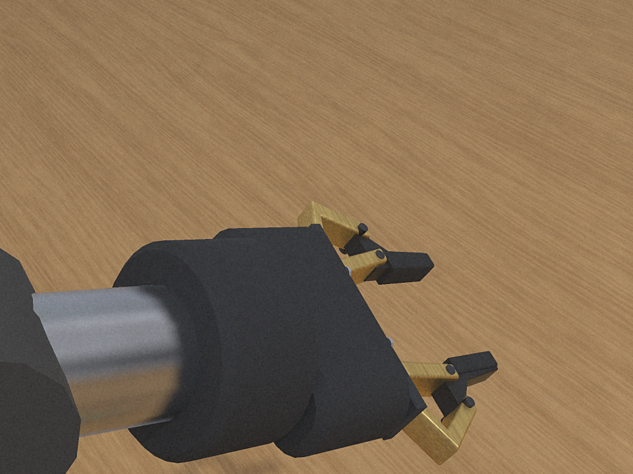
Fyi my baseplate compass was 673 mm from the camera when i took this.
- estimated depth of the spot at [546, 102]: 1405 mm
